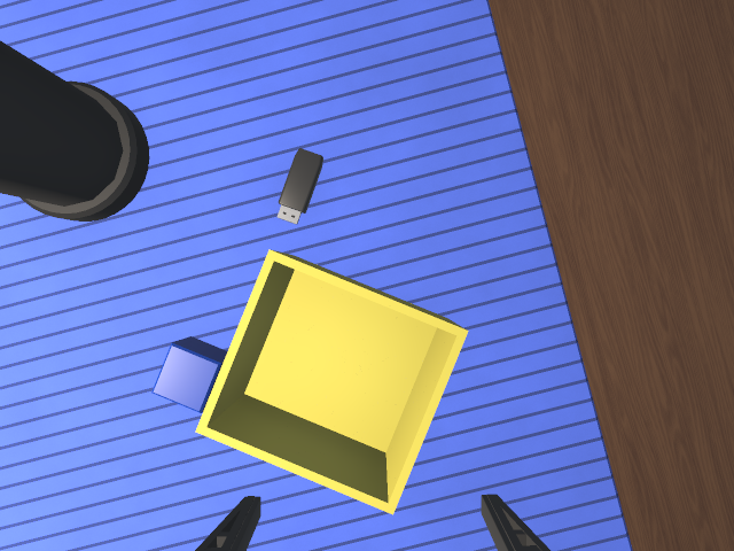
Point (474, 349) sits 324 millimeters from the camera.
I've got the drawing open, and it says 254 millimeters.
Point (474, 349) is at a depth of 254 millimeters.
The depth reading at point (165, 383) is 231 millimeters.
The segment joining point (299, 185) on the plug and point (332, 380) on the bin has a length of 104 millimeters.
